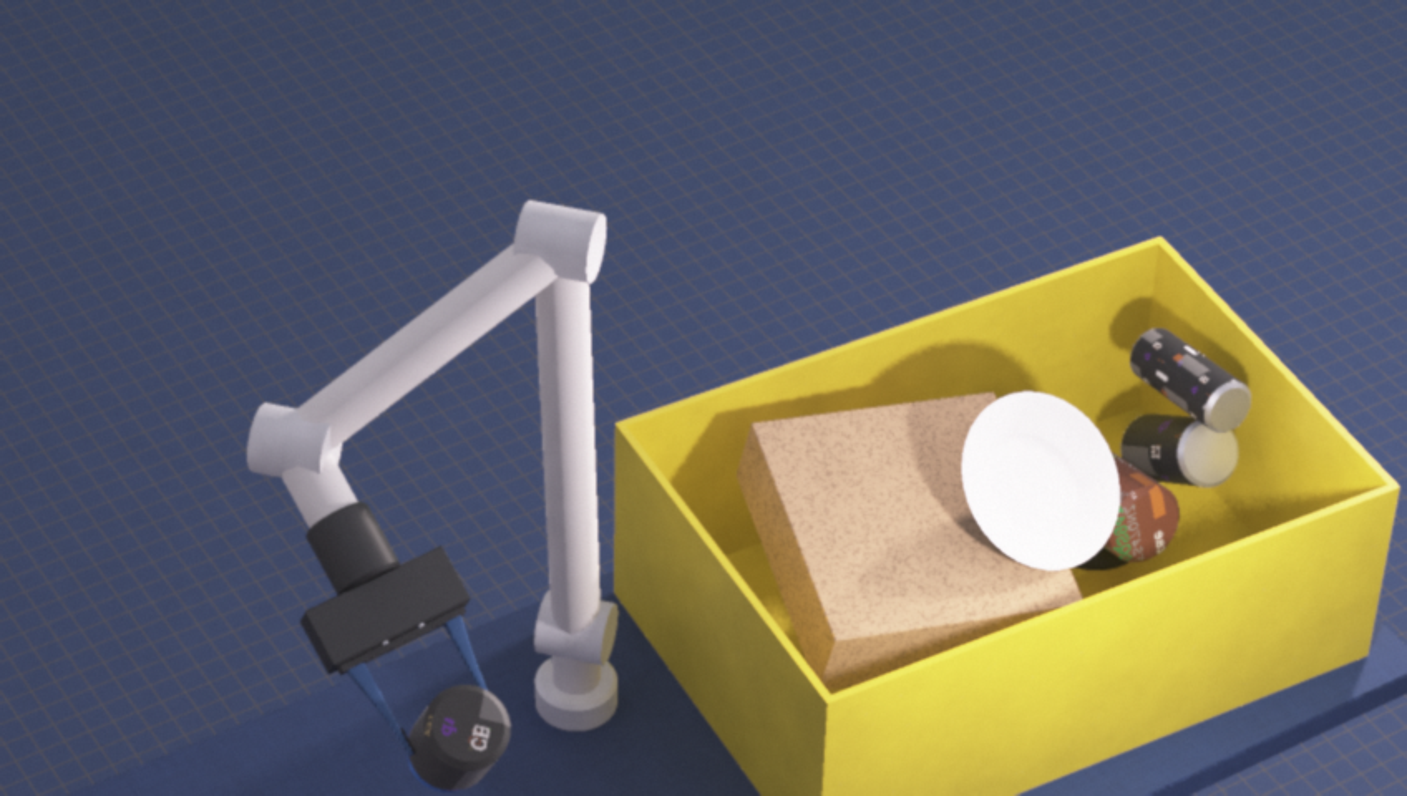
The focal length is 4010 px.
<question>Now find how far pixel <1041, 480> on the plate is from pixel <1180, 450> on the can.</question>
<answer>0.17 m</answer>
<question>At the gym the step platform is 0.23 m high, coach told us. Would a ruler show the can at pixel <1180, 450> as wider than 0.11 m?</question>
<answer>no</answer>
